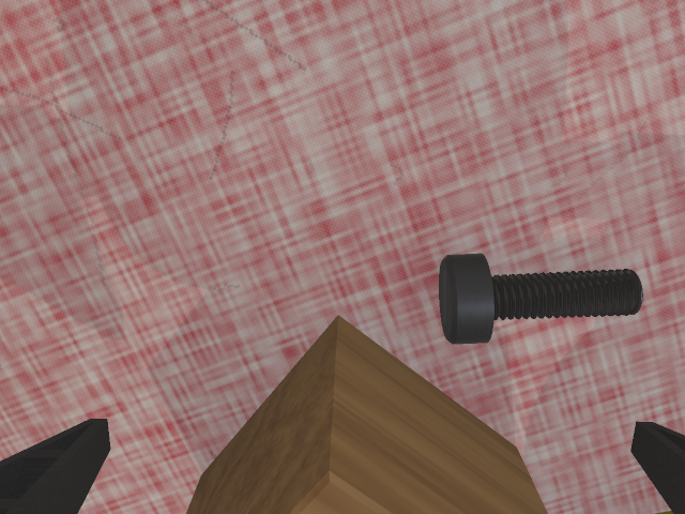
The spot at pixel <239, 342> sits 131 millimetres from the camera.
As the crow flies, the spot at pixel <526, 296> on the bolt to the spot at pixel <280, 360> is 58 millimetres.
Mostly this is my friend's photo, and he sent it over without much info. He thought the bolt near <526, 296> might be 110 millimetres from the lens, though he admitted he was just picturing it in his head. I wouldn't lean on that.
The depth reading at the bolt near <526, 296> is 113 millimetres.
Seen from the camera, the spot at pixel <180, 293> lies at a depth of 128 millimetres.
